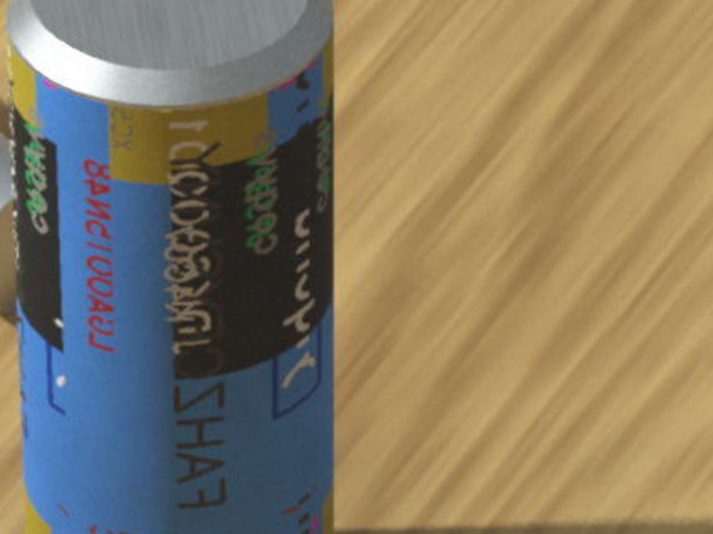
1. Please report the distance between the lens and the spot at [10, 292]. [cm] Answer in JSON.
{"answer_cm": 110.8}
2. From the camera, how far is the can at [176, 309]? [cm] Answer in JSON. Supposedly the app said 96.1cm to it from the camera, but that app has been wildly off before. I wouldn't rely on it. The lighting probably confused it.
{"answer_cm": 96.3}
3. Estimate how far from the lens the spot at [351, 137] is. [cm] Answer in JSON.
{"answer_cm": 115.8}
